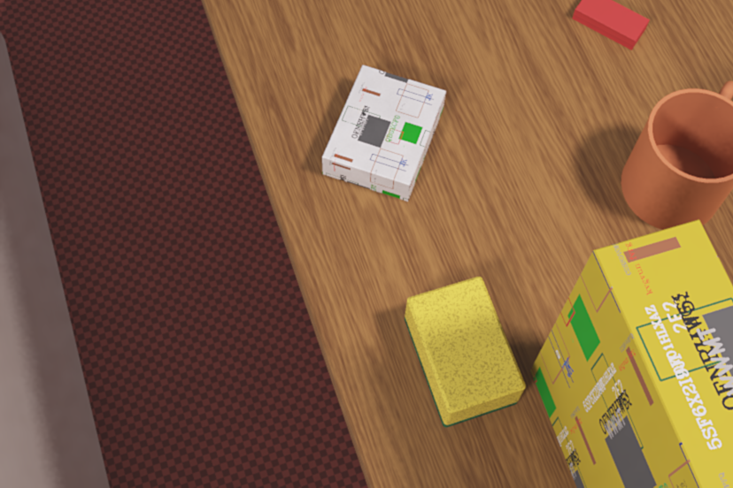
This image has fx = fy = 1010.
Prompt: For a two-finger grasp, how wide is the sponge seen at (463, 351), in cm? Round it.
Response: 6 cm.

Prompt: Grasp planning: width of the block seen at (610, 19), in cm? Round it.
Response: 3 cm.

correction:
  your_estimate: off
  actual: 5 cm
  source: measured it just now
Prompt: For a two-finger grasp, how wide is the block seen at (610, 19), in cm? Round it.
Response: 5 cm.

